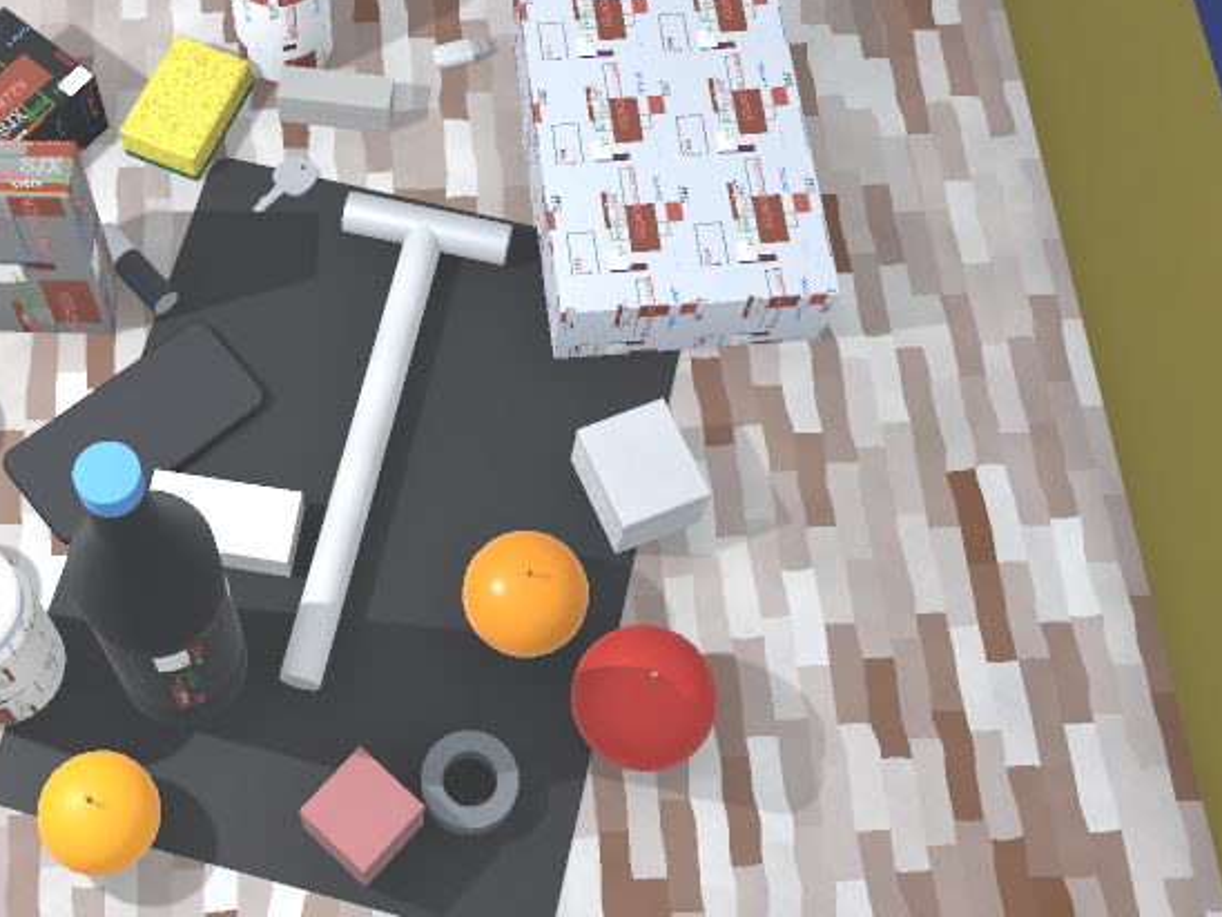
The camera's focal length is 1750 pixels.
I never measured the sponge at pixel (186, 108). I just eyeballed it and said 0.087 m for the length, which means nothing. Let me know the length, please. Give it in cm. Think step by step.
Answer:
Depth ≈ 119.5 cm
Opposite edges: (153, 164), (219, 50)
Size in the image = √((219 − 153)² + (164 − 50)²) = 132 px
True size = depth × size in the image ÷ focal length = 119.5 × 132 ÷ 1750 = 9.0 cm
